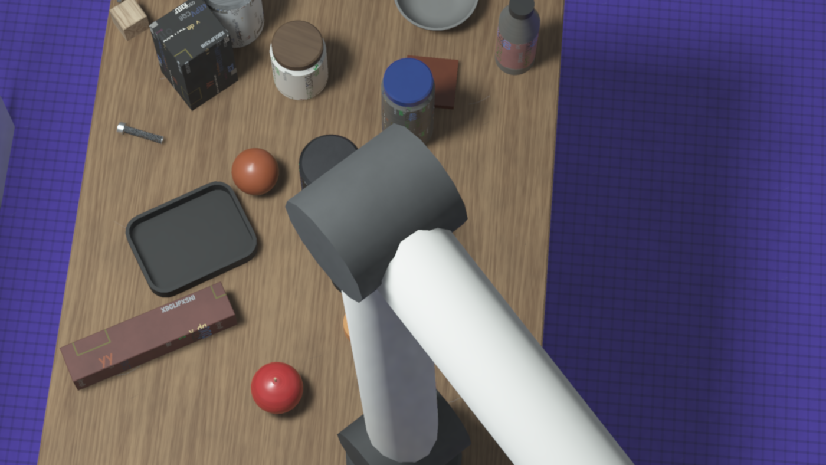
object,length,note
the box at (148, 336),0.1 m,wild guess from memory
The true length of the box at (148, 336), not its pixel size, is 0.2 m.
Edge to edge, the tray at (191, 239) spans 0.14 m.
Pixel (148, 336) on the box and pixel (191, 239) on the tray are 0.14 m apart.
